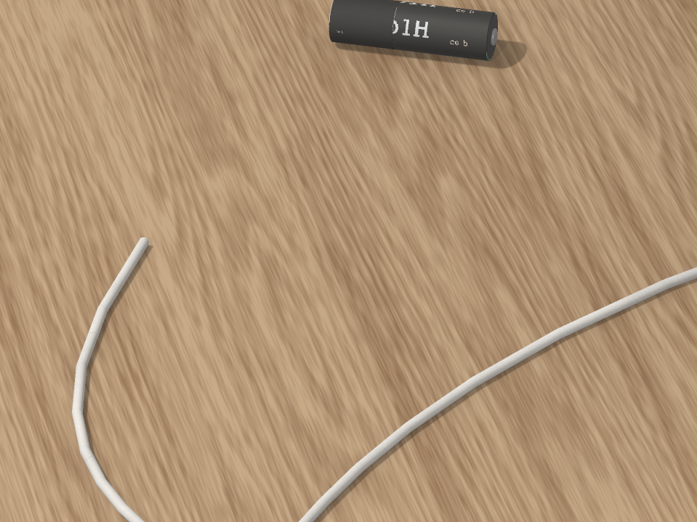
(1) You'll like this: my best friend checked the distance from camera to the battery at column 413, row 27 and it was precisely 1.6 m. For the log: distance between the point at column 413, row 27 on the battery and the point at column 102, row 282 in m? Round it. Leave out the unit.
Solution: 0.2
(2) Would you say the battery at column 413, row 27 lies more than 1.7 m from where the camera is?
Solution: No
